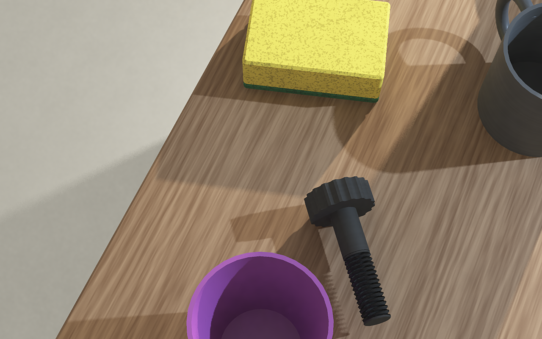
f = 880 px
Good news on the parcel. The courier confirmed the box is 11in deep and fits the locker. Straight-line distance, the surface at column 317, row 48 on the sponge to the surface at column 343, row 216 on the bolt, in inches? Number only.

5.3

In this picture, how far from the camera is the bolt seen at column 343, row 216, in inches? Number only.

24.2

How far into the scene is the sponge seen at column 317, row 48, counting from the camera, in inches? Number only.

26.1

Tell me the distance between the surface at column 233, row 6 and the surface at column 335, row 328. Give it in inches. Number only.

48.6

